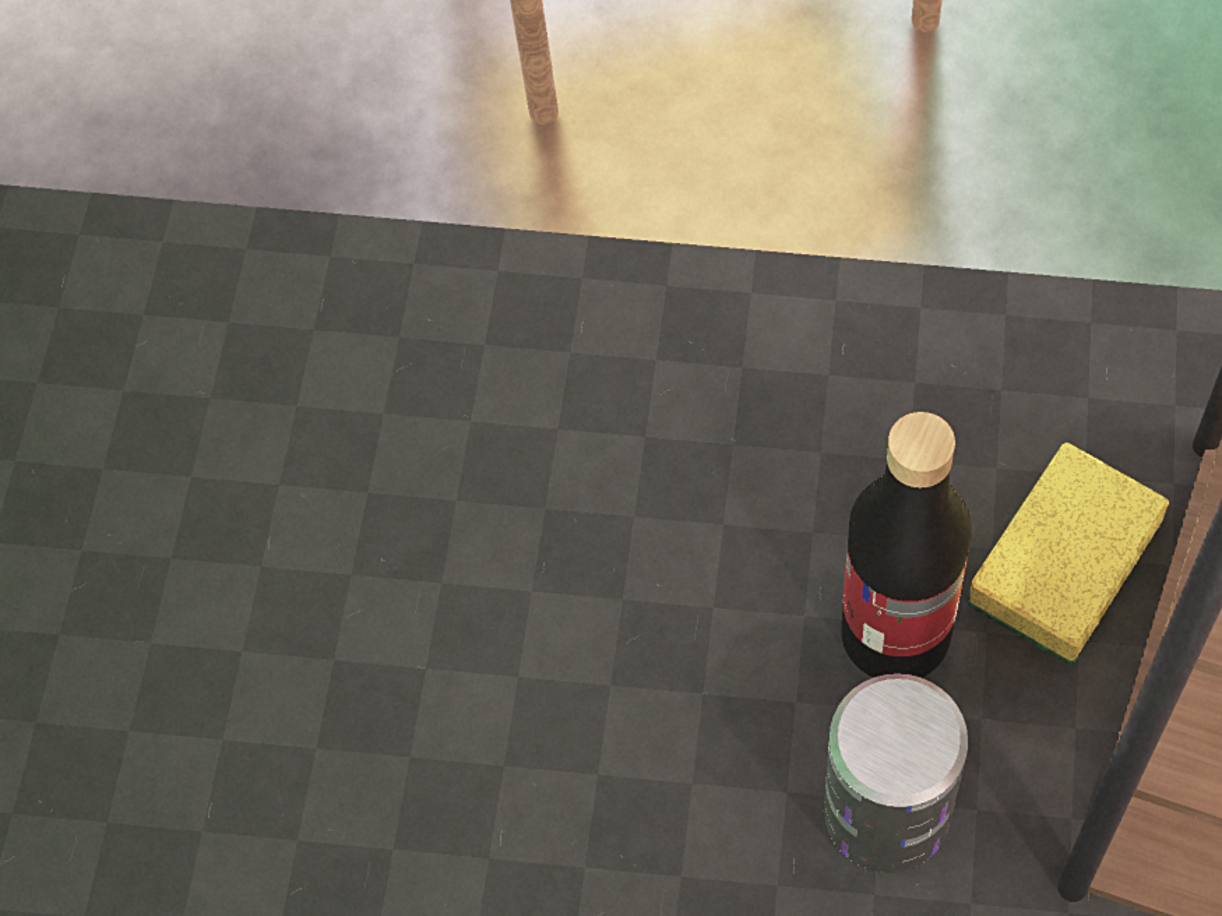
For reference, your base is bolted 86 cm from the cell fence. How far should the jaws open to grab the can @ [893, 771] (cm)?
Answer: That'd be about 6.3 cm.
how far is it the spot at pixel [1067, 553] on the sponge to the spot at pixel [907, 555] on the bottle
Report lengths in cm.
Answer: Around 16.7 cm, point to point.
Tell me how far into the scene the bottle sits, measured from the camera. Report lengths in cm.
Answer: I'd say 106.1 cm.
